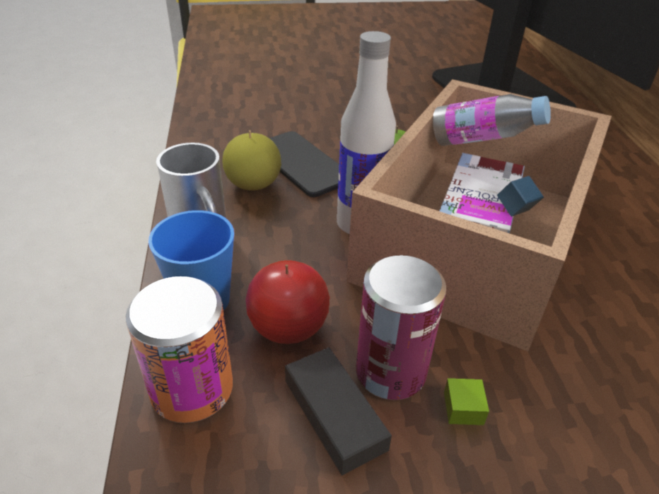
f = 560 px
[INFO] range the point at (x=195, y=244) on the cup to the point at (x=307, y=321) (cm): 16
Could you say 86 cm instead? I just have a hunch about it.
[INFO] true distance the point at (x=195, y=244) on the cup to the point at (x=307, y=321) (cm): 16
